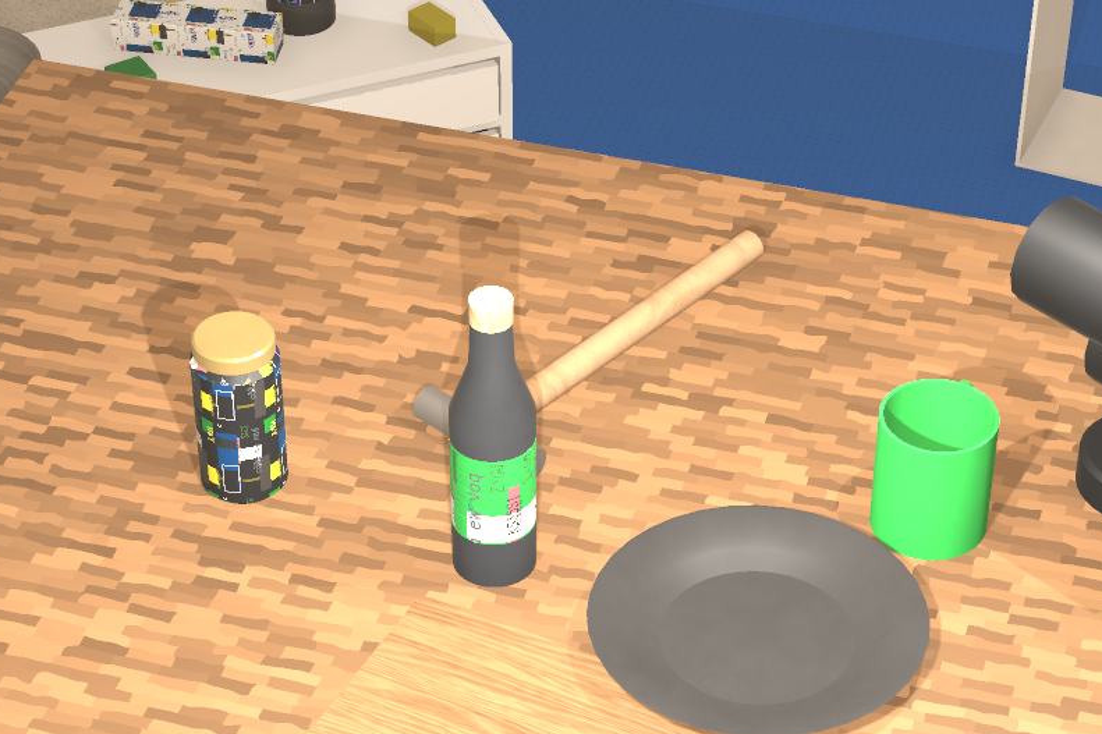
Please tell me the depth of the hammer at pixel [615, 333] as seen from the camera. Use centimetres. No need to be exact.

246 centimeters

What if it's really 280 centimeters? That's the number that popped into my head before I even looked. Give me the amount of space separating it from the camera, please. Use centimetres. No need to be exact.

246 centimeters

